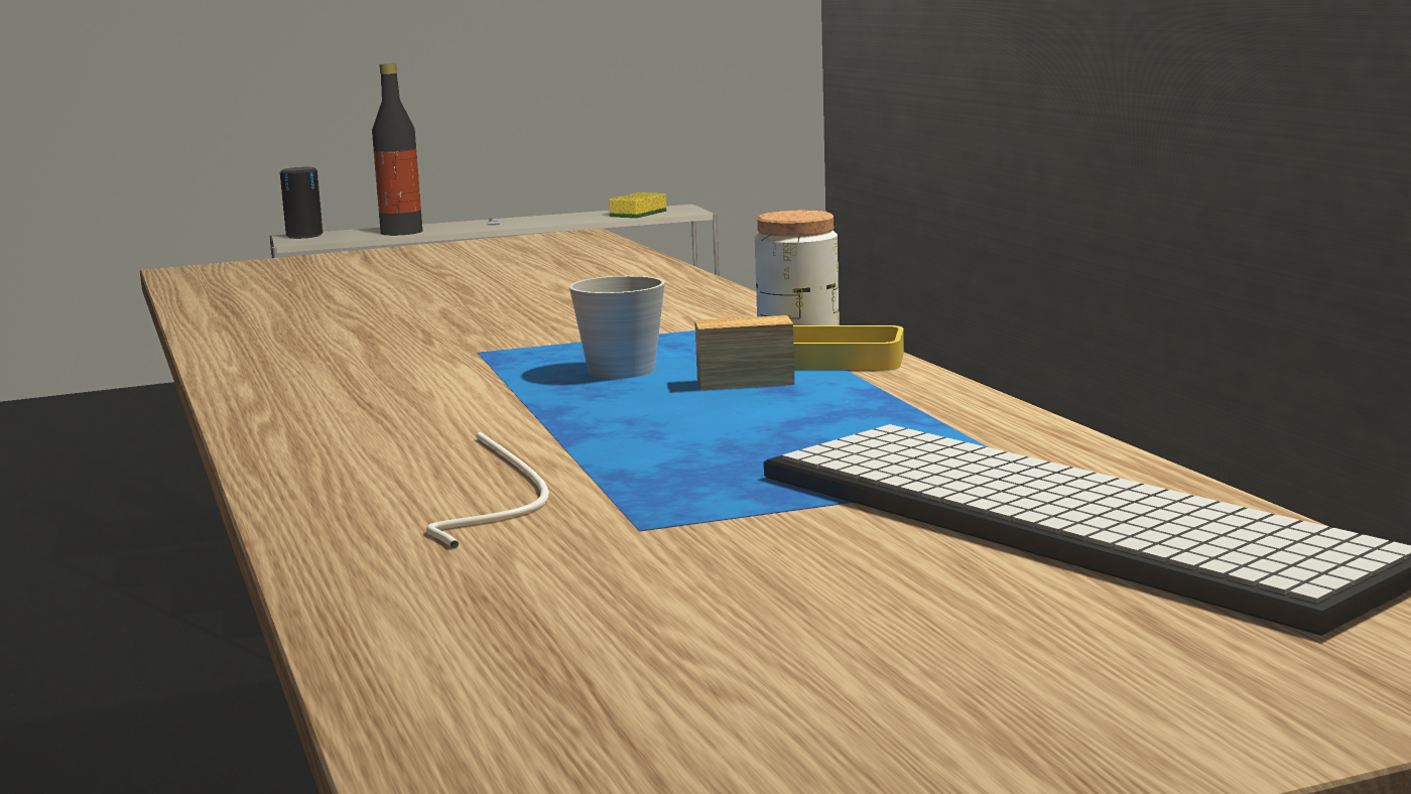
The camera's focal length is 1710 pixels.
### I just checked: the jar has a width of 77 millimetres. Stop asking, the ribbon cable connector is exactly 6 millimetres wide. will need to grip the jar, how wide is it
The jar measures 77 millimetres across.

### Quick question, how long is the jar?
The overall length of the jar works out to 108 millimetres.

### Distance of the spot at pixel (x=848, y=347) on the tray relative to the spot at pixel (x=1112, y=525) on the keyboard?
The Euclidean distance from the spot at pixel (x=1112, y=525) on the keyboard to the spot at pixel (x=848, y=347) on the tray measures 526 millimetres.

